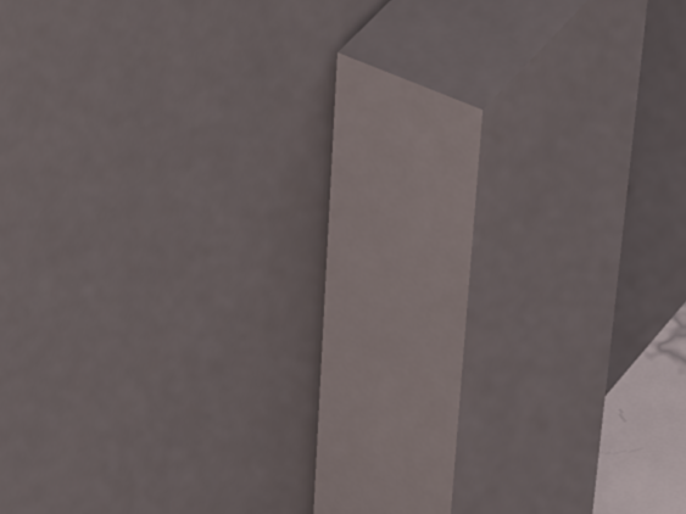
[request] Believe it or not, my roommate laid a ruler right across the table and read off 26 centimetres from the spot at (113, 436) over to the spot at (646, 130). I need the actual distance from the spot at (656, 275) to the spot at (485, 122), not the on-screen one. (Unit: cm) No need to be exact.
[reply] Roughly 26 centimetres
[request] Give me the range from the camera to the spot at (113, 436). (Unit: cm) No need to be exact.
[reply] Roughly 90 centimetres
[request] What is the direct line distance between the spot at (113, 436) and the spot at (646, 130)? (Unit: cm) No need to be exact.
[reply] 26 centimetres
